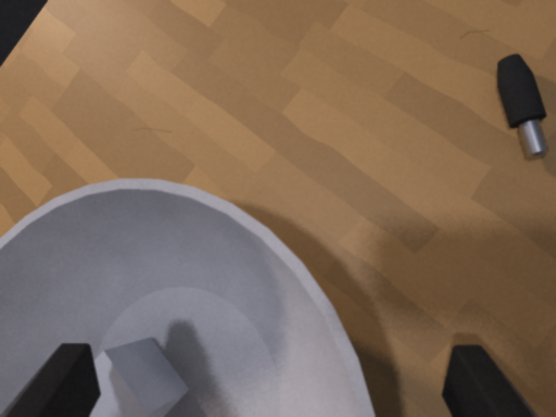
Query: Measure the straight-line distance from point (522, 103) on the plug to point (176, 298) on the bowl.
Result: about 12.7 centimeters
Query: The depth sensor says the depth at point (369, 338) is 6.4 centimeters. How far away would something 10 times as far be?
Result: 64 centimeters
